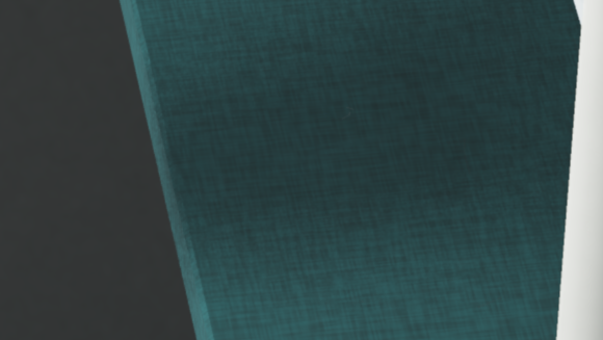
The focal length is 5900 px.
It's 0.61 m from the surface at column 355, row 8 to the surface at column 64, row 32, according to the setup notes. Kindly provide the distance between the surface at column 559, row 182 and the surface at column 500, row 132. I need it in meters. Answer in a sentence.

Taking depth into account, the surface at column 559, row 182 and the surface at column 500, row 132 are 0.04 m apart.

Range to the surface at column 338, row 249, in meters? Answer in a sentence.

Relative to the camera, the surface at column 338, row 249 sits at a depth of 2.24 m.

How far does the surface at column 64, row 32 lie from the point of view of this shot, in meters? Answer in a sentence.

Relative to the camera, the surface at column 64, row 32 sits at a depth of 2.94 m.

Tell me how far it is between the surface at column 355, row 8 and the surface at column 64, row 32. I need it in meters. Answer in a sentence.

The Euclidean distance from the surface at column 355, row 8 to the surface at column 64, row 32 measures 0.61 m.

